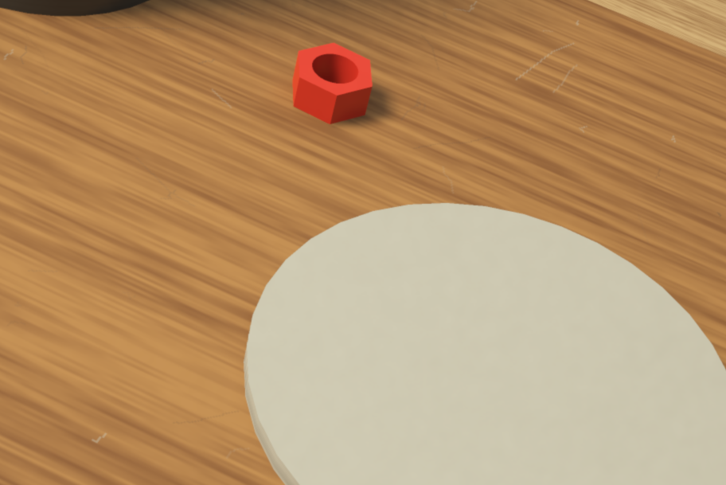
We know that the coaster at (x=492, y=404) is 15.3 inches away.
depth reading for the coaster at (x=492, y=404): 15.3 inches.
